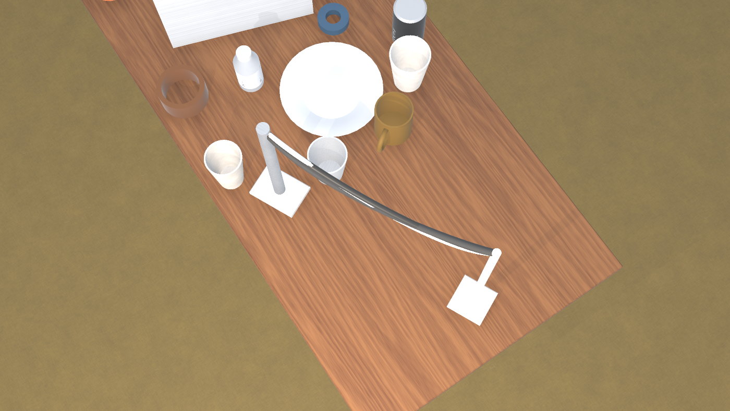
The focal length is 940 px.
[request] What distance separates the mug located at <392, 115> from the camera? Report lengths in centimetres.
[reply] 189 cm
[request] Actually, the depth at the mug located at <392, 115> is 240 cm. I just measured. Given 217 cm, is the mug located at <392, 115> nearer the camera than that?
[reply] No
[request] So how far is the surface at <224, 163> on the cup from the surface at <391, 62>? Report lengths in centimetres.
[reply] 48 cm
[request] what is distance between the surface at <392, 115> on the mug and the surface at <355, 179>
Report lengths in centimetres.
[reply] 20 cm
